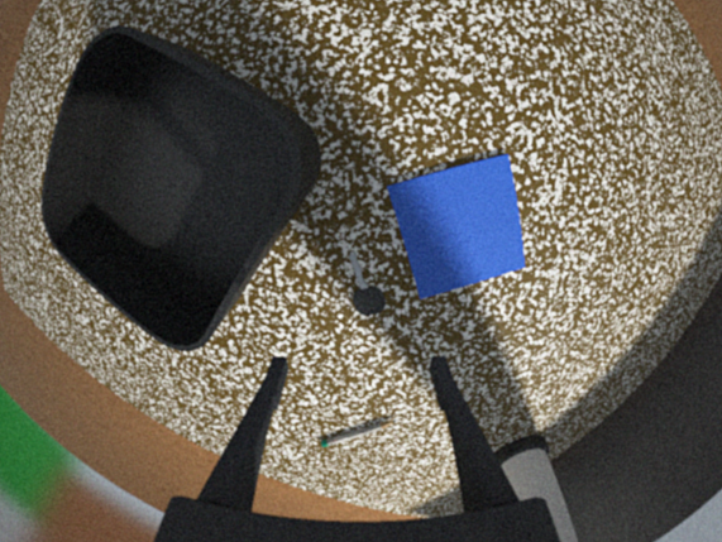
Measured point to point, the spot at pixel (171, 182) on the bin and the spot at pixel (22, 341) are 276.5cm apart.
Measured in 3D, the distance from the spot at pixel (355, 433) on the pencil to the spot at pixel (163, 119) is 36.3cm.
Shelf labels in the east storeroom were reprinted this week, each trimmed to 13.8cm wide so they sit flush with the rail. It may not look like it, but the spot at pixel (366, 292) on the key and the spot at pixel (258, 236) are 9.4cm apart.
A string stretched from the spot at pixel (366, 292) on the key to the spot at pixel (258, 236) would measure 9.4cm.
